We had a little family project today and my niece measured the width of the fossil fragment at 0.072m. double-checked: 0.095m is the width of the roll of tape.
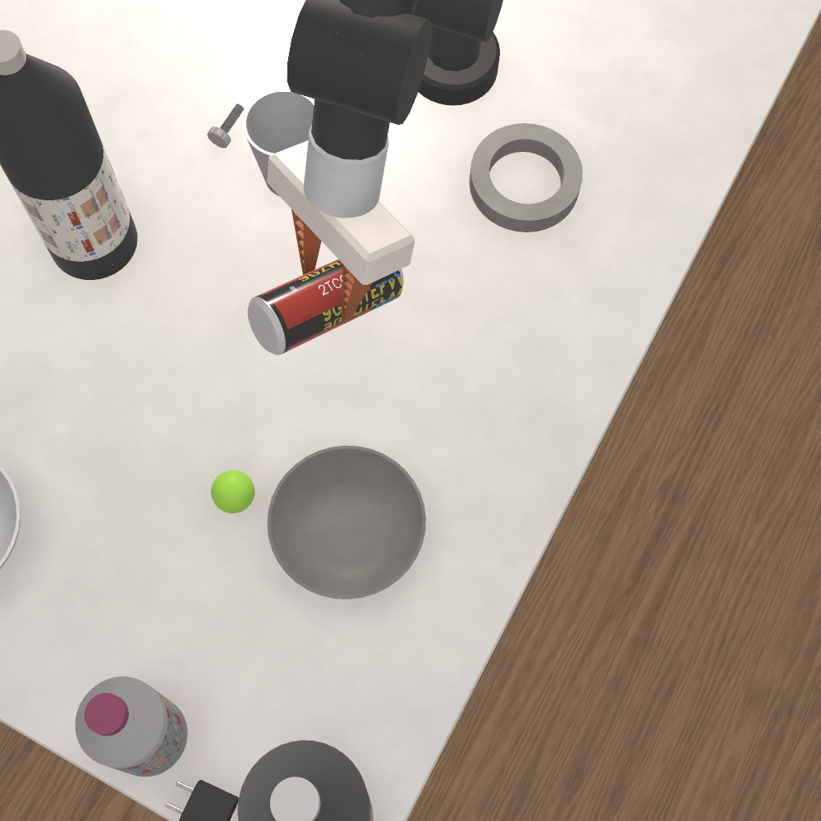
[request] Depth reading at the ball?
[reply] 0.93m
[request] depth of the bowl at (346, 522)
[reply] 0.953m
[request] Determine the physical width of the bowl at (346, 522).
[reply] 0.121m
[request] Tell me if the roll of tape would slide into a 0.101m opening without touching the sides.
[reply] yes
